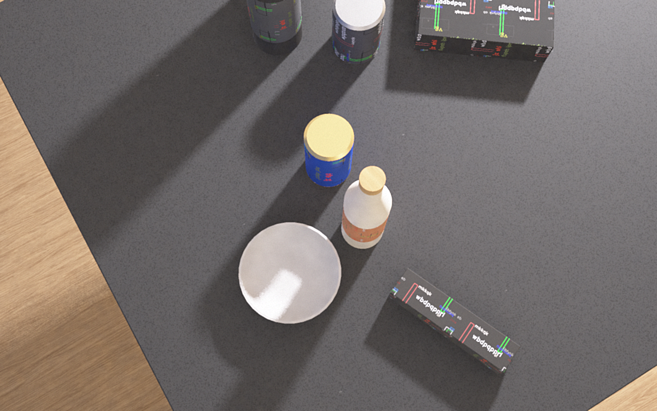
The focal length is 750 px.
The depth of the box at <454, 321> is 100 centimetres.
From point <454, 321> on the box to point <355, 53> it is 41 centimetres.
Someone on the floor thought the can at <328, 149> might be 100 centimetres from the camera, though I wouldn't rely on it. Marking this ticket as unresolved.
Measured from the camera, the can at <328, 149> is 97 centimetres away.
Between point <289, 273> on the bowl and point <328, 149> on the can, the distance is 19 centimetres.
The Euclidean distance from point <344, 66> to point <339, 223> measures 25 centimetres.
